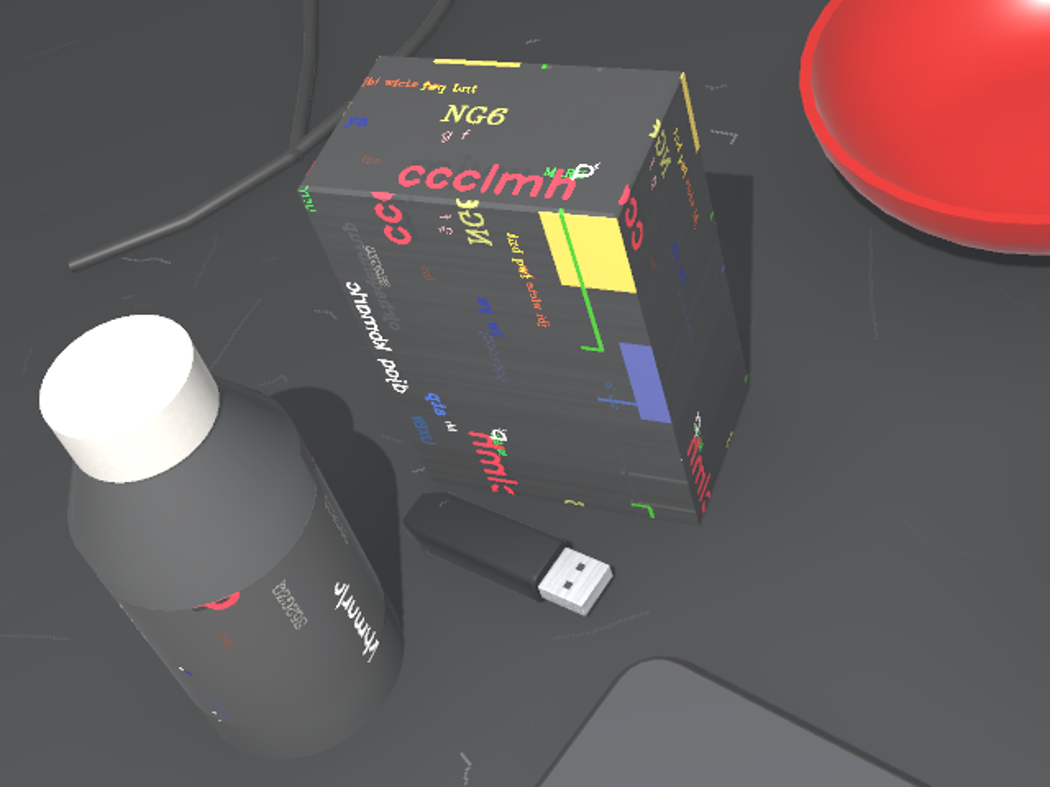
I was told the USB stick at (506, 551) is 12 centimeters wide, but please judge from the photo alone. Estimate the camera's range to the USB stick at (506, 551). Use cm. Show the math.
Real size ≈ 1.5 cm
Edges: (493, 580), (518, 522)
Apparent size = √((518 − 493)² + (580 − 522)²) = 63 px
Focal length ≈ 1640 px
Depth = focal length × real size / apparent size = 1640 × 1.5 / 63 = 39.0 cm
